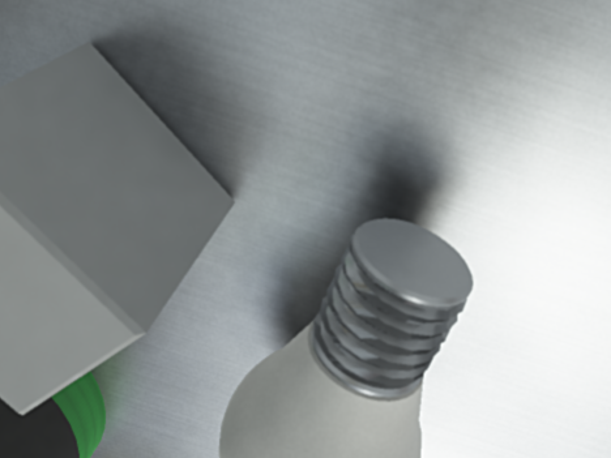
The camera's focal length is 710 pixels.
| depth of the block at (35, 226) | 11.6 centimetres |
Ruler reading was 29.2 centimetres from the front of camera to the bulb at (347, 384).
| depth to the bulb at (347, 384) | 29.2 centimetres |
